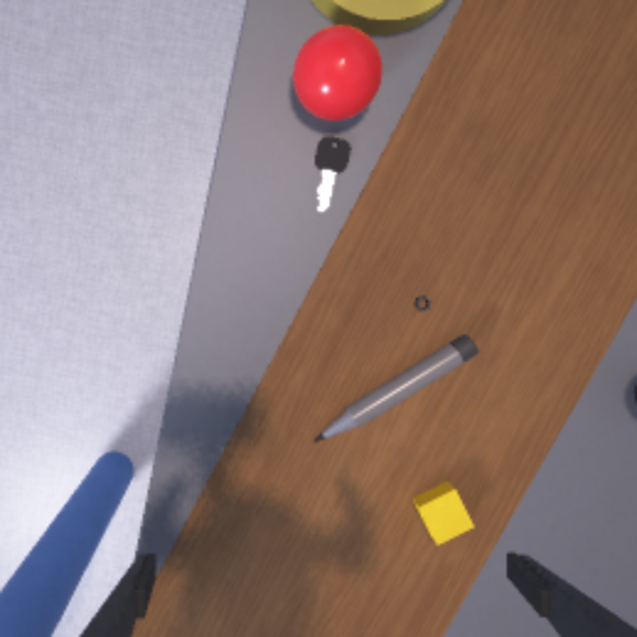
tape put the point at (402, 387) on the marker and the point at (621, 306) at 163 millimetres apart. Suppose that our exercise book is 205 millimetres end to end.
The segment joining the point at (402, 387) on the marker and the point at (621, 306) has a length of 163 millimetres.
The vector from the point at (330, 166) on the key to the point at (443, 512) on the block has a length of 245 millimetres.
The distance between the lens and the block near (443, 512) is 403 millimetres.
